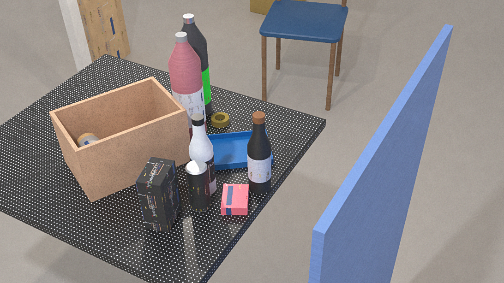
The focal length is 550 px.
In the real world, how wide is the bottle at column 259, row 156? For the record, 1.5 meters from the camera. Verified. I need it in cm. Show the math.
Depth ≈ 150.0 cm (as stated)
Endpoints: (247, 152), (271, 152)
Span in pixels = 271 - 247 = 24 px
Physical span = depth × span in pixels / focal length = 150.0 × 24 / 550 = 6.5 cm
